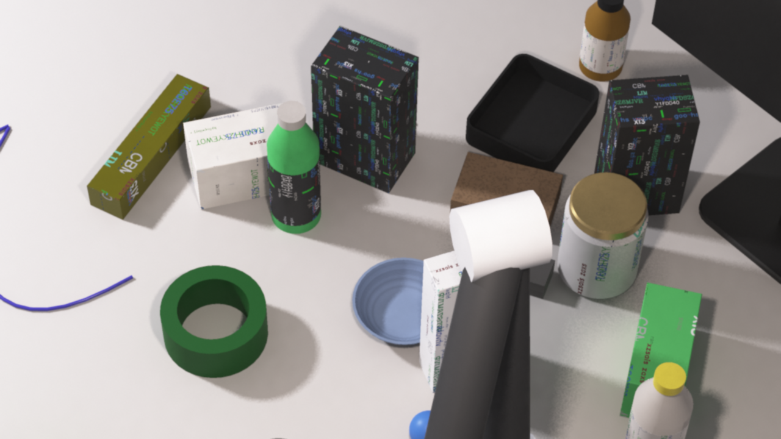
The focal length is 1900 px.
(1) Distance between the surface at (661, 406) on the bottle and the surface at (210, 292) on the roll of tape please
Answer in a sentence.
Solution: From the surface at (661, 406) on the bottle to the surface at (210, 292) on the roll of tape it is 1.7 ft.
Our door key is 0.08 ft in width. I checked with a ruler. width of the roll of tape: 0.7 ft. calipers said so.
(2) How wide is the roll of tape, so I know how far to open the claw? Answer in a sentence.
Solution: The width of the roll of tape is 0.7 ft.
